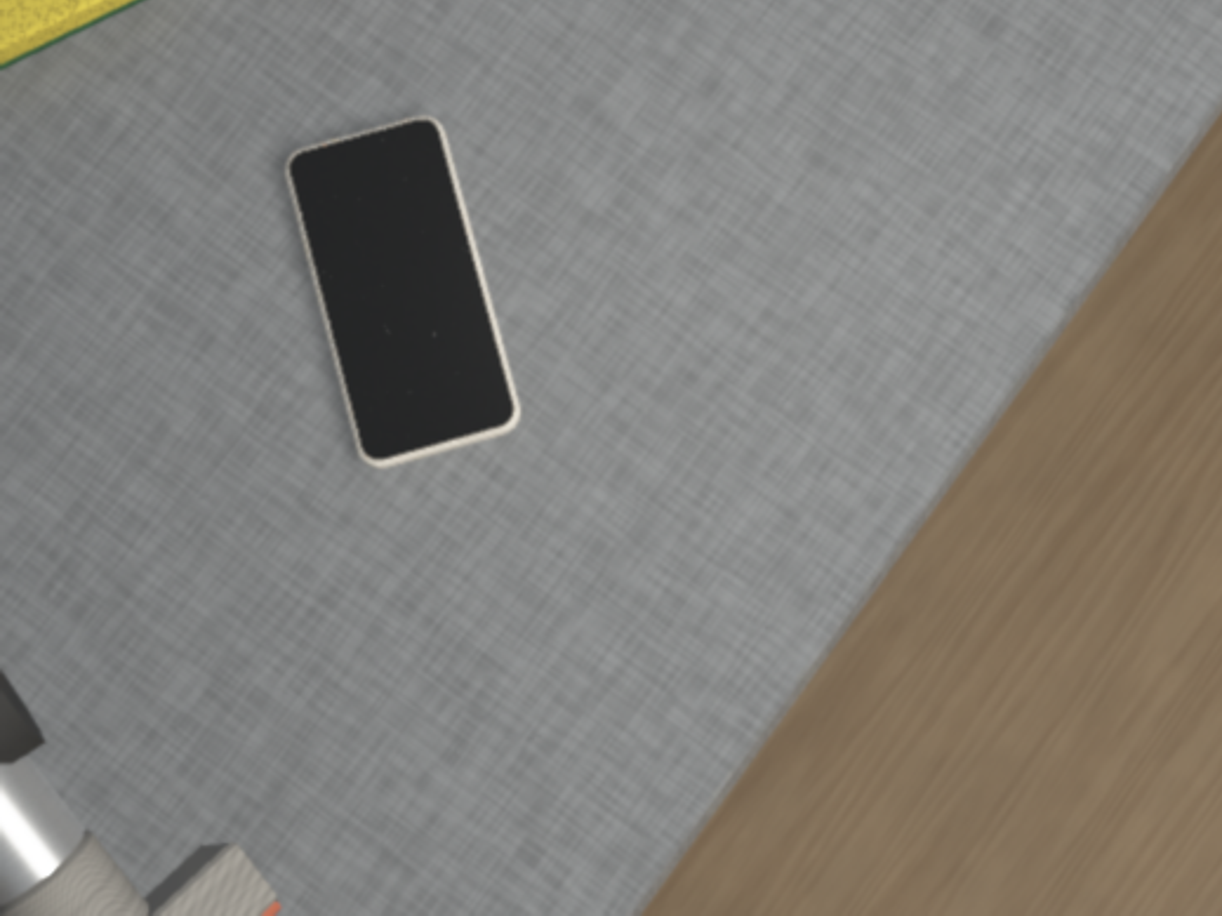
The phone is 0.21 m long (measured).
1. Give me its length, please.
The span of the phone along its longest direction is 0.21 m.
